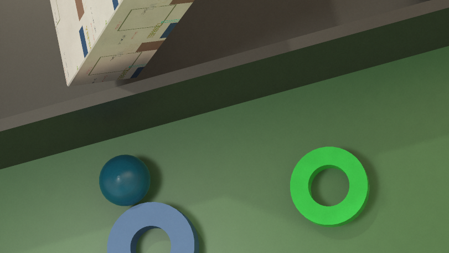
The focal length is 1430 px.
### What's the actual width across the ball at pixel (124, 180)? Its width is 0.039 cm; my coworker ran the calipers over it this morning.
About 0.039m, going by the photo. Is 0.039 cm a typo?

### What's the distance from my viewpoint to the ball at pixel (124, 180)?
1.093m

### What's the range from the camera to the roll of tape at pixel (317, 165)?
1.101m

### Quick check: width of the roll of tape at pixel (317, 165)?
0.061m

